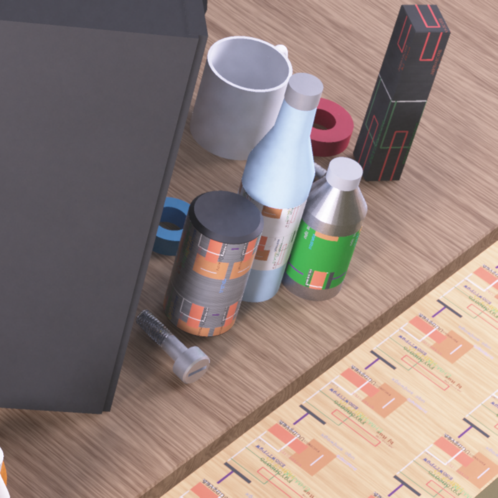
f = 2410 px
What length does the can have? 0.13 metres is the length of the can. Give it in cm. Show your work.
Physical span = 13.0 cm, as given
There's nothing to calculate: the length is 13.0 cm.
